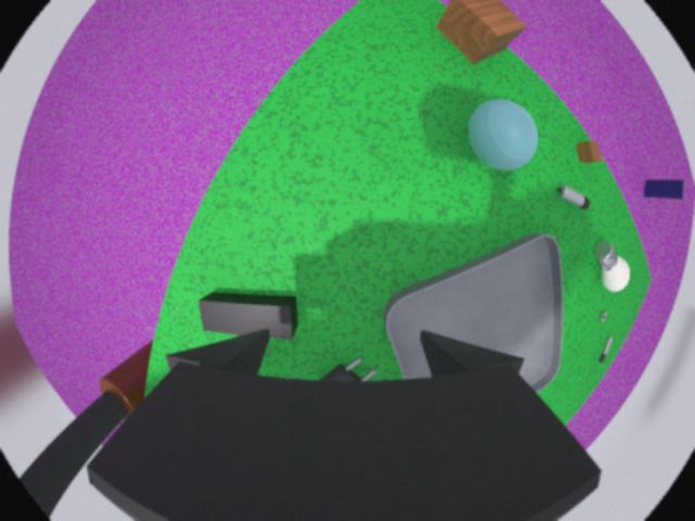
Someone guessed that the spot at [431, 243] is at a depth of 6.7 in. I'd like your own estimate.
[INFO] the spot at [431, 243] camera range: 7.4 in.
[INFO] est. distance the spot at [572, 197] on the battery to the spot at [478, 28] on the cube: 7.1 in.
